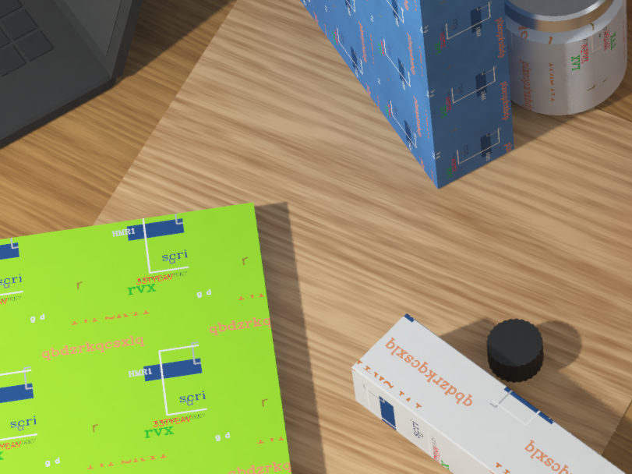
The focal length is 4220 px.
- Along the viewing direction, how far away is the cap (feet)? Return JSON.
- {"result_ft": 7.8}
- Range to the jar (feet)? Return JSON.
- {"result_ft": 7.9}
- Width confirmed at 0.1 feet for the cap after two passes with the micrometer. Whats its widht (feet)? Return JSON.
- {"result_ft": 0.1}
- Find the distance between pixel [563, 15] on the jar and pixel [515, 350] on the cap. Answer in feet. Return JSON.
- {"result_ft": 0.6}
